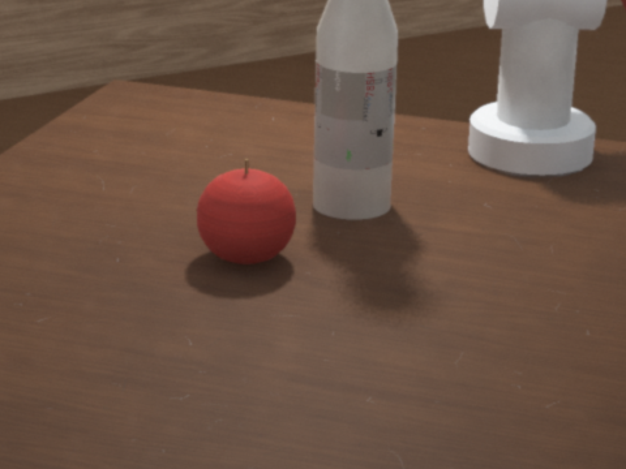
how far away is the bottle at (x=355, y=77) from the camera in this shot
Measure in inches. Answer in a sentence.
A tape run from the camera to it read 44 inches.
The range from the camera to the bottle at (x=355, y=77) is 44 inches.

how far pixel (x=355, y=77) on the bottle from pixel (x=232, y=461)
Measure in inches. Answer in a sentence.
Pixel (x=355, y=77) on the bottle and pixel (x=232, y=461) are 15 inches apart.

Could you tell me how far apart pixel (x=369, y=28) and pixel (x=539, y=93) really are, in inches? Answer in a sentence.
Taking depth into account, pixel (x=369, y=28) and pixel (x=539, y=93) are 8 inches apart.

